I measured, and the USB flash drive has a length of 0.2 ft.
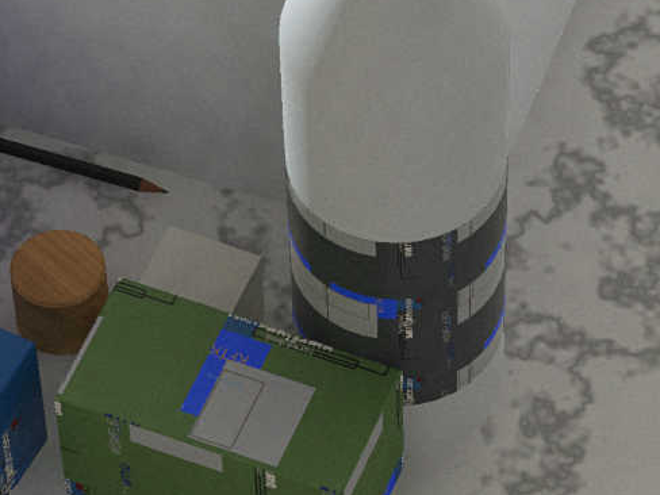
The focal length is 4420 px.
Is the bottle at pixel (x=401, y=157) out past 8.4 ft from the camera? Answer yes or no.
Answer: No
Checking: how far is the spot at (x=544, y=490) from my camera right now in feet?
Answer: Somewhere near 6 ft.
